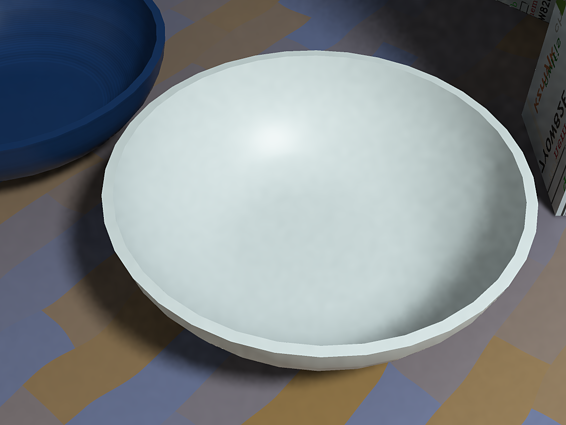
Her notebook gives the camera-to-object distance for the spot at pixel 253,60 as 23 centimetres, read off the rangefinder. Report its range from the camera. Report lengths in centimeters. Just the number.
23
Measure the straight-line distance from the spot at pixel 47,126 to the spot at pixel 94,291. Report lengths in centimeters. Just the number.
7.3
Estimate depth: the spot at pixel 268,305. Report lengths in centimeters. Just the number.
20.2
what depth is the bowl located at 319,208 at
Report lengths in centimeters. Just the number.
22.8
